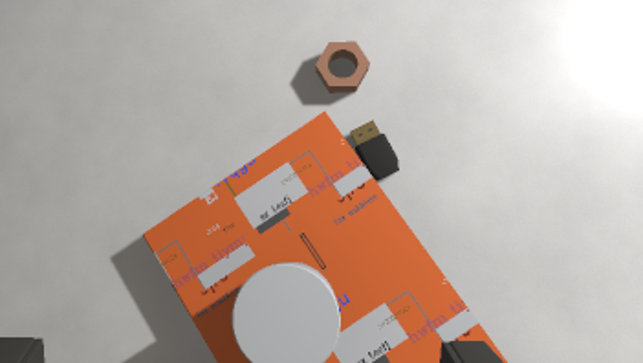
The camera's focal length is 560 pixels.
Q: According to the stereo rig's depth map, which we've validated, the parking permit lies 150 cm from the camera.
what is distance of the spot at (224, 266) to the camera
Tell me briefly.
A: Estimated at 29.4 cm.
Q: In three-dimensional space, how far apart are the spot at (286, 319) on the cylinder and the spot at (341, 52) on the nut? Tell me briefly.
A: About 15.1 cm apart.
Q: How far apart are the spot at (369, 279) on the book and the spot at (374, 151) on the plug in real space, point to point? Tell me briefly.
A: Roughly 6.8 cm.
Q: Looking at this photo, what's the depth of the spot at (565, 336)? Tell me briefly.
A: It's 31 cm away.
